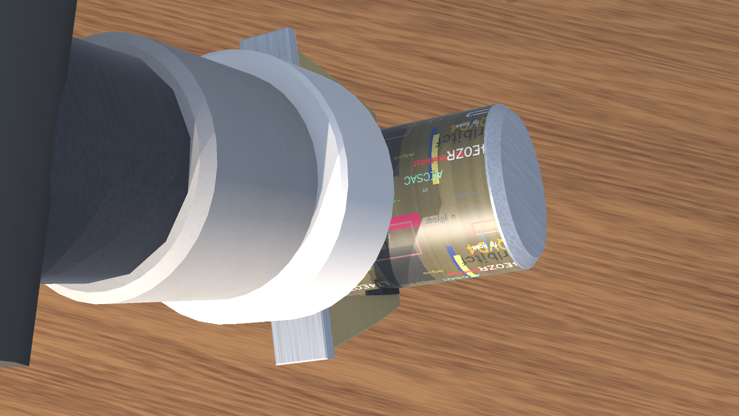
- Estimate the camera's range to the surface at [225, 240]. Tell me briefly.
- The surface at [225, 240] sits 25 centimetres from the camera.
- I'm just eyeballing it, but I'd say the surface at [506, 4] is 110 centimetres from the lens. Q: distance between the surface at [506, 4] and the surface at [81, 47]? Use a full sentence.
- The 3D distance between the surface at [506, 4] and the surface at [81, 47] comes to 42.7 centimetres.
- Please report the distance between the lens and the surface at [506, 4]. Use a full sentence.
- The distance between the lens and the surface at [506, 4] is 61.1 centimetres.
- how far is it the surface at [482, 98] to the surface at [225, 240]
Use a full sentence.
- The direct distance between the surface at [482, 98] and the surface at [225, 240] works out to 37.1 centimetres.
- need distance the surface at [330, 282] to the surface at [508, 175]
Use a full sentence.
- The direct distance between the surface at [330, 282] and the surface at [508, 175] works out to 9.9 centimetres.
